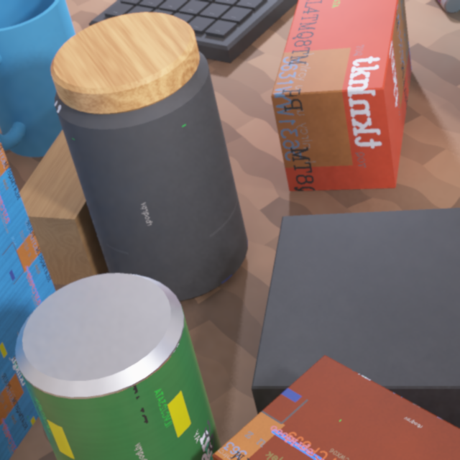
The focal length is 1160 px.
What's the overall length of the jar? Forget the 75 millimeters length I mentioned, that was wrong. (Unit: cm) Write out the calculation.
Distance ≈ 60.1 cm
Opposite edges: (114, 17), (185, 300)
Size in the image = √((185 − 114)² + (300 − 17)²) = 292 px
Actual size = distance × size in the image ÷ focal length = 60.1 × 292 ÷ 1160 = 15.1 cm
